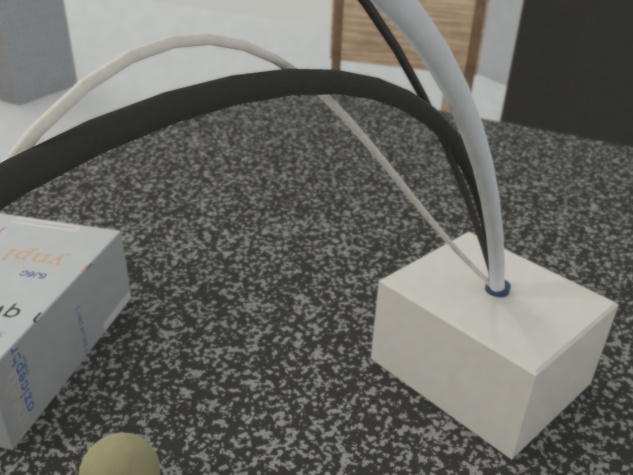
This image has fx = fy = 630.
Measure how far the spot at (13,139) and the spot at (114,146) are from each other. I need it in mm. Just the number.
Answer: 2968
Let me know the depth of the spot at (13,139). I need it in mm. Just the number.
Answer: 2792
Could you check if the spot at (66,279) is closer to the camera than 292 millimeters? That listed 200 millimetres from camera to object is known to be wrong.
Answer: No.
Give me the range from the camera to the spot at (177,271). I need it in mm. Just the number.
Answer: 547
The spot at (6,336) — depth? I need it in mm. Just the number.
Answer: 371
